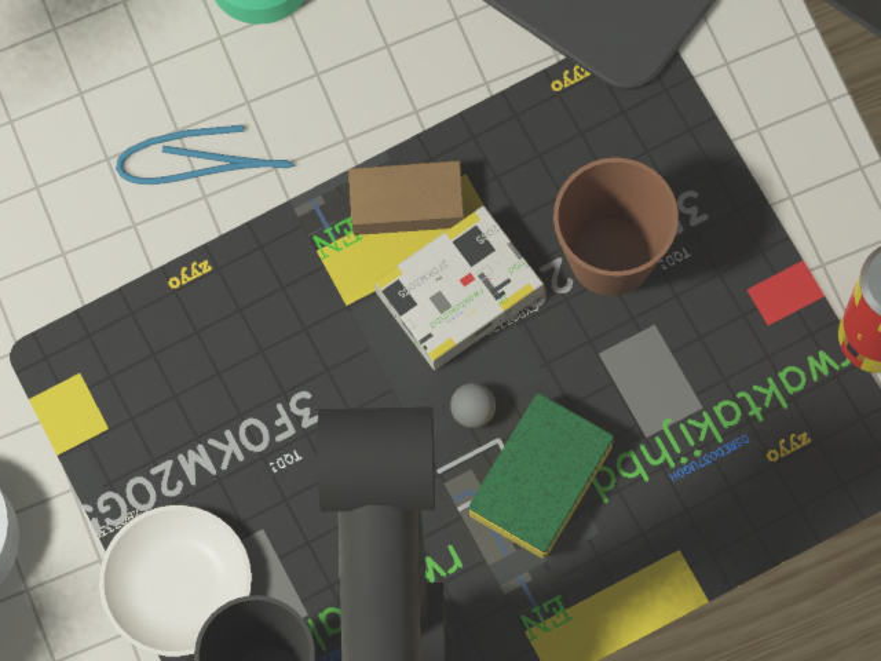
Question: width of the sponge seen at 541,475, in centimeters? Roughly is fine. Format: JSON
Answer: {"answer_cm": 6}

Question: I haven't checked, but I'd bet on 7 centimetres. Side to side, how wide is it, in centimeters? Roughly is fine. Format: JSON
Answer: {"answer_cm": 6}

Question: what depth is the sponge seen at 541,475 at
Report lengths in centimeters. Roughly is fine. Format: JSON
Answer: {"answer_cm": 191}

